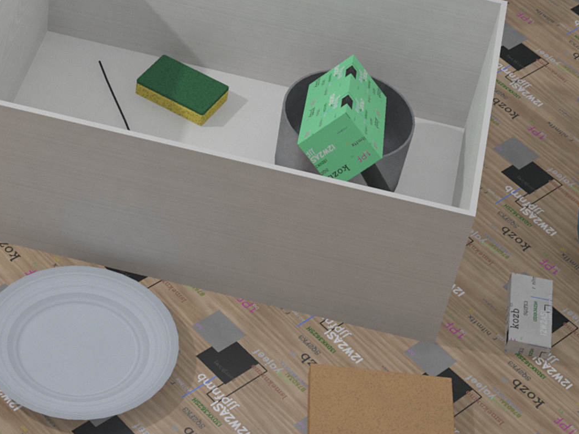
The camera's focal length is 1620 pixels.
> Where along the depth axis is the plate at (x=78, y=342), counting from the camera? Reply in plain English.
The range from the camera to the plate at (x=78, y=342) is 185 cm.
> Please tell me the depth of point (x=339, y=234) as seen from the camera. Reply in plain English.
In camera coordinates, point (x=339, y=234) has a depth of 183 cm.
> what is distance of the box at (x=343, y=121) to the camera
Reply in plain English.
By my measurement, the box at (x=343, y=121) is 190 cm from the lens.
Relative to the camera, the box at (x=343, y=121) sits at a depth of 190 cm.
